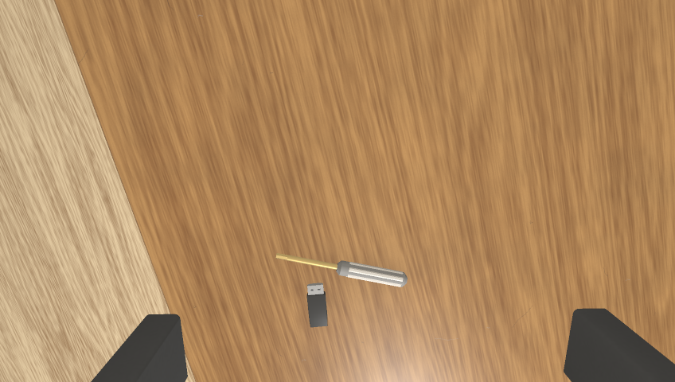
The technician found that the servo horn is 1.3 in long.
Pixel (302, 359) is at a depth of 14 in.
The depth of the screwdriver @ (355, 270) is 13 in.
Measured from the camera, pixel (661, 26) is 12 in away.
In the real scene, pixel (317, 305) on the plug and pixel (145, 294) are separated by 40 in, point to point.
